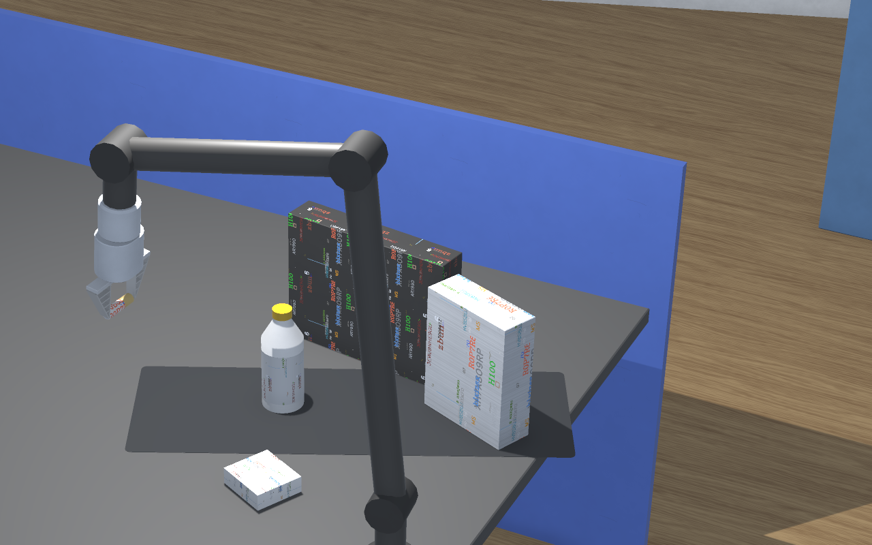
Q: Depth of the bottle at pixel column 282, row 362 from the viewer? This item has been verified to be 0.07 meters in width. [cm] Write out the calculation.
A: Physical size ≈ 7.0 cm (your figure)
Endpoints: (261, 358), (303, 358)
Size in pixels = 303 − 261 = 42 px
Focal length ≈ 1960 px
Depth = focal length × physical size / size in pixels = 1960 × 7.0 / 42 = 326.7 cm
